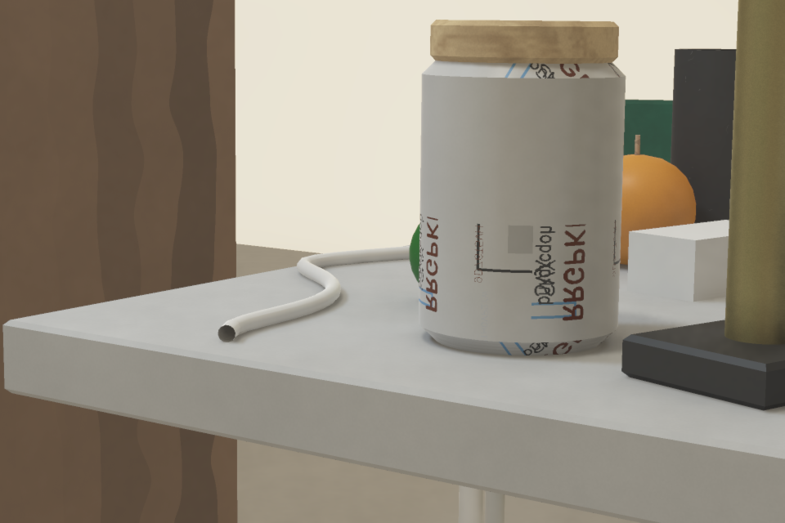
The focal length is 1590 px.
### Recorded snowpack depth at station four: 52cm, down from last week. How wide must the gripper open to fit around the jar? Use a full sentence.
Measured across, the jar comes to 7.4cm.

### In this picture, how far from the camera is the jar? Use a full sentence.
The jar is at a depth of 56.5cm.

